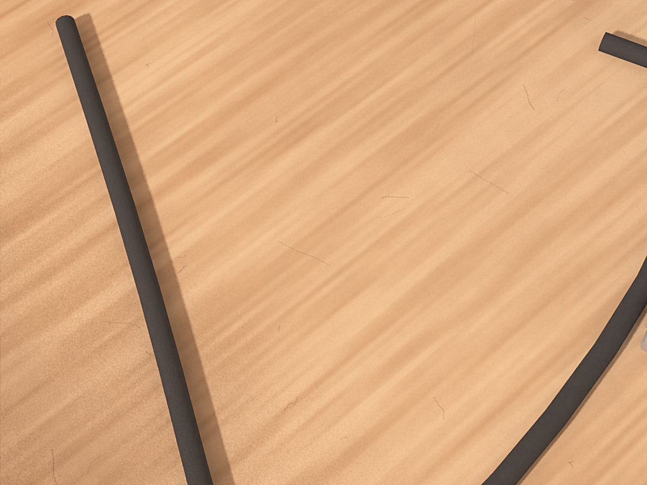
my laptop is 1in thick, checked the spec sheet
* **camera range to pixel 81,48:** 14.9in
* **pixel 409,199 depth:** 13.9in
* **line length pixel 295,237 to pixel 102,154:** 2.6in
